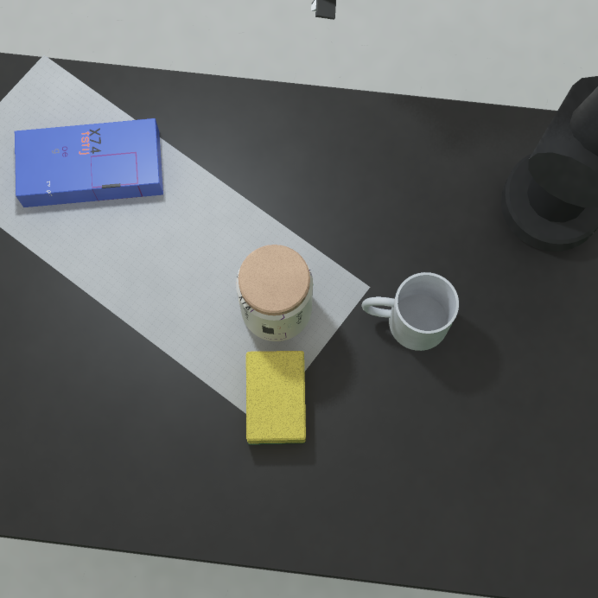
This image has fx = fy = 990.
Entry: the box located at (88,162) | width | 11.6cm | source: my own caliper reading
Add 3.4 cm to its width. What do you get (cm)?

15 cm

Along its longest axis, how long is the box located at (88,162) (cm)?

21.3 cm

